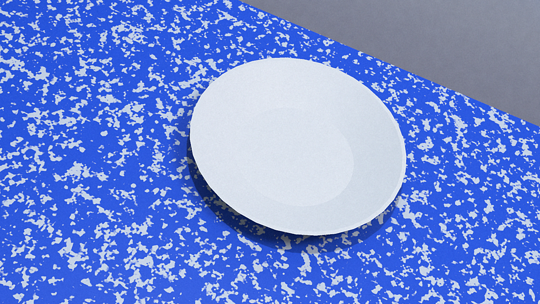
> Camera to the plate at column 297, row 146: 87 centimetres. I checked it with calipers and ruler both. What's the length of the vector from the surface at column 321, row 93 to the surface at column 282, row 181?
11.5 centimetres
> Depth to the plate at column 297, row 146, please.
87 centimetres
